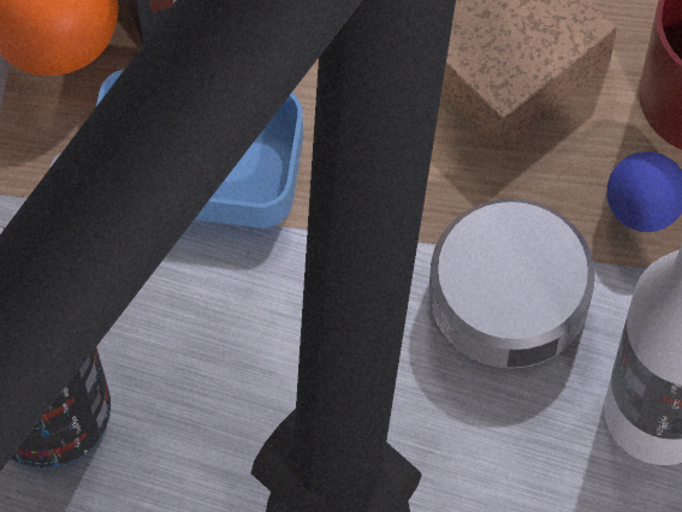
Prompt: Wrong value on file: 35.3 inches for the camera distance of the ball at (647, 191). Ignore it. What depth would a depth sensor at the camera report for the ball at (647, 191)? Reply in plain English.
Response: 48.4 inches.

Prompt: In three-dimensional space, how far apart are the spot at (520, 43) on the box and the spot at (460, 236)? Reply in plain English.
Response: It comes to 4.6 inches.

